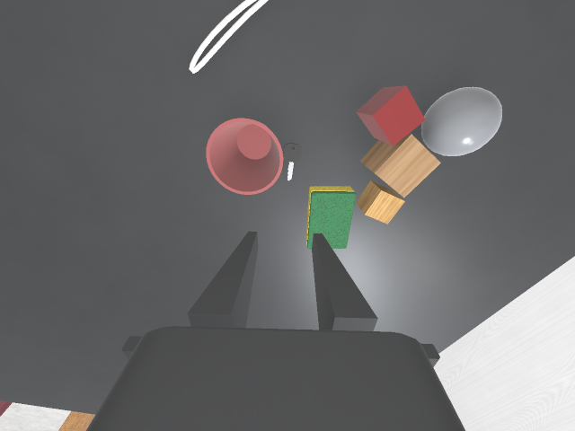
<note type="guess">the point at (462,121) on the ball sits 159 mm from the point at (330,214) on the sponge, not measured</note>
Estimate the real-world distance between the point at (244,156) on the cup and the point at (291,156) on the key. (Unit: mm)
57 mm.
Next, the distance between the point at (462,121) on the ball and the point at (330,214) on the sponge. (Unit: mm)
160 mm.
